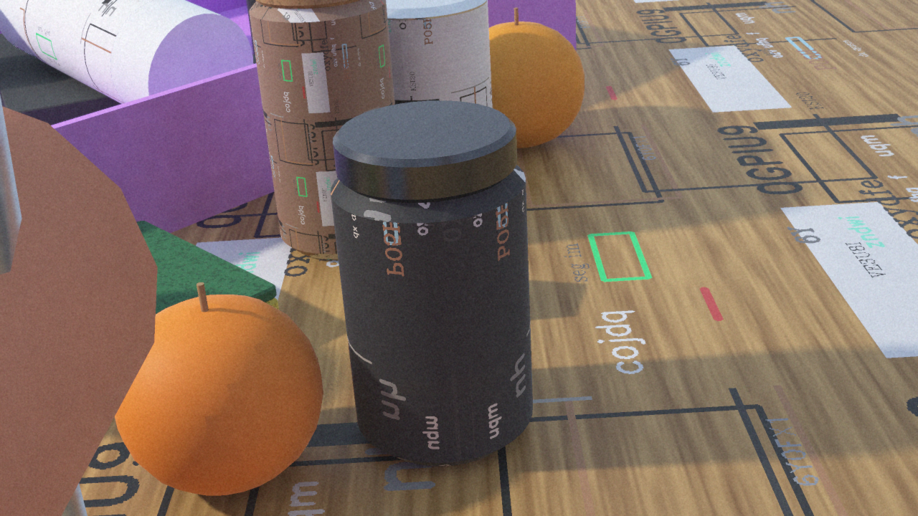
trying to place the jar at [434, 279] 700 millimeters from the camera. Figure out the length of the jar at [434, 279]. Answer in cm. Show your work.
Depth ~ 39.1 cm
Opposite edges: (422, 101), (448, 465)
Size in pixels = sqrt((448 - 422)**2 + (465 - 101)**2) = 365 px
Focal length ~ 1100 px
True size = depth * size in pixels / focal length = 39.1 * 365 / 1100 = 13.0 cm
